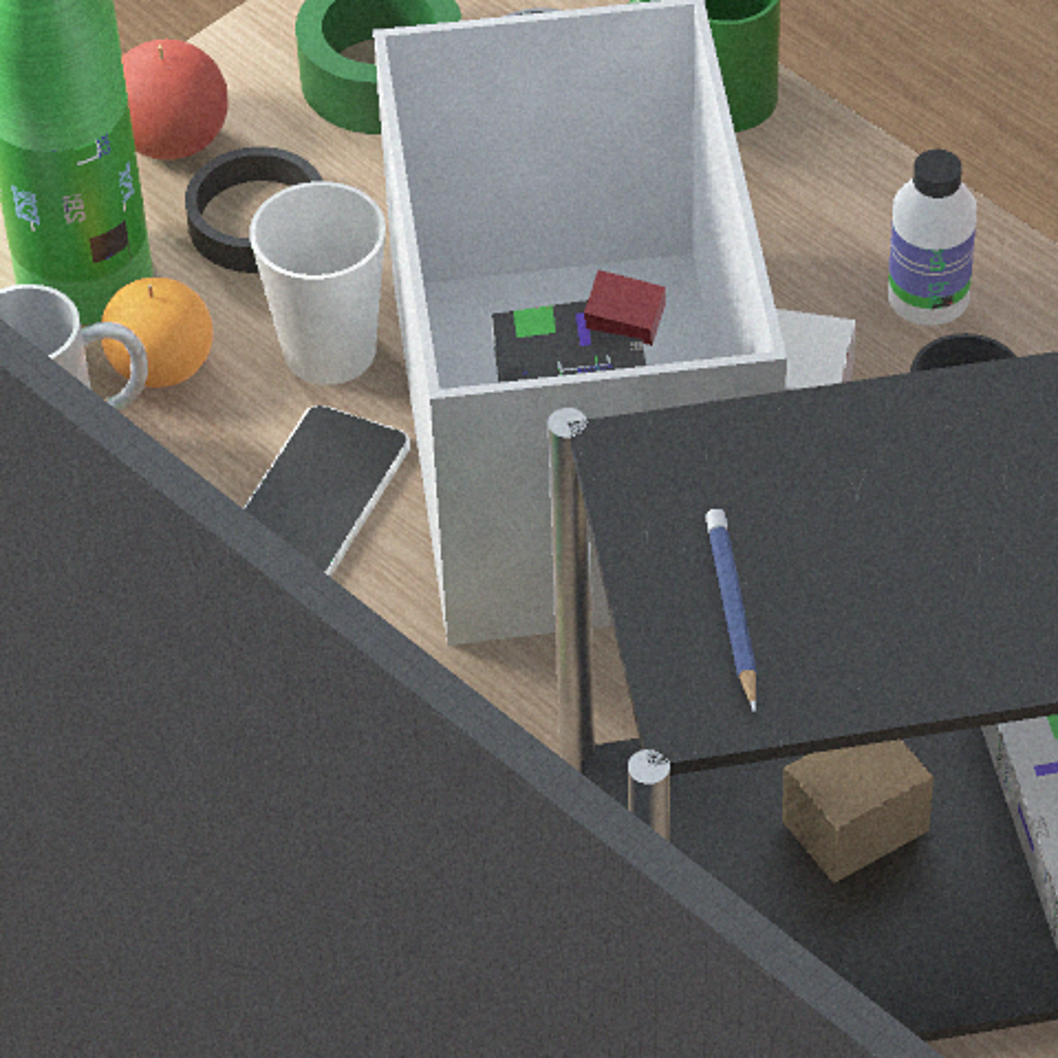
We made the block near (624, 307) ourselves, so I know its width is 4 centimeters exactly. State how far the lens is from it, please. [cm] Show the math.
Actual span = 4.0 cm (as stated)
Opposite edges: (590, 298), (660, 316)
Span in pixels = sqrt((660 - 590)^2 + (316 - 298)^2) = 72 px
Focal length ≈ 3940 px
Distance from the camera = focal length * actual span / span in pixels = 3940 * 4.0 / 72 = 218.9 cm
